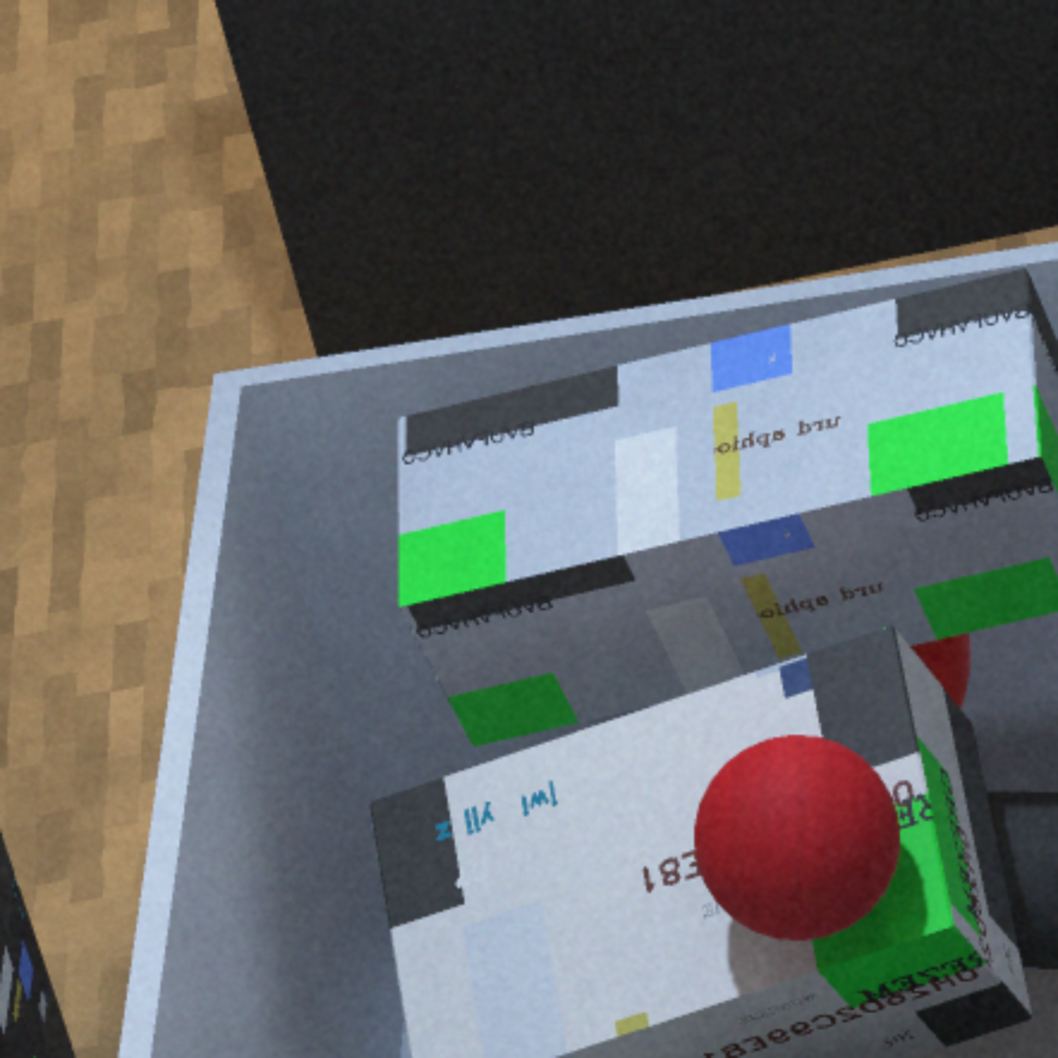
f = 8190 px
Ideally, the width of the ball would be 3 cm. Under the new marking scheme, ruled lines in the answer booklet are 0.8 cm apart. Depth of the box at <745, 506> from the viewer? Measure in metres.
About 2.3 meters

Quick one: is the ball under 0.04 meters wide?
No

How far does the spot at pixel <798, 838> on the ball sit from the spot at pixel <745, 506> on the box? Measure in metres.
About 0.13 meters

